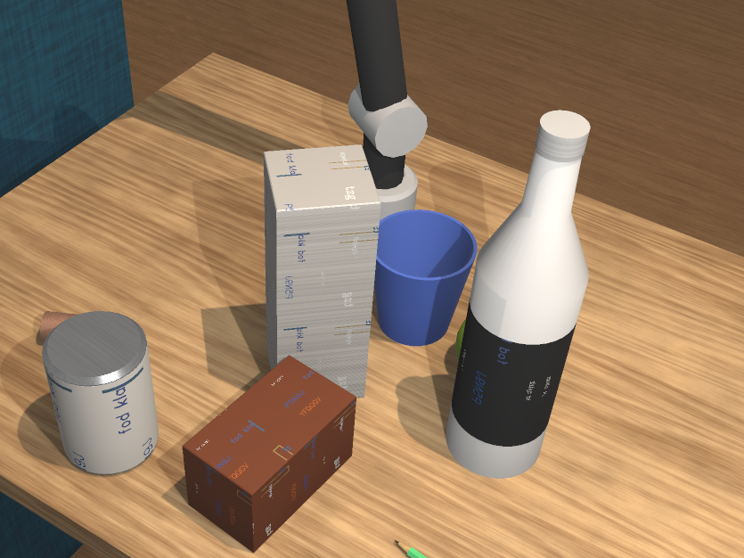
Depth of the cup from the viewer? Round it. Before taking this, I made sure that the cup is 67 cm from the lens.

The camera is 67 cm from the cup.

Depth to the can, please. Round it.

53 cm from the camera.

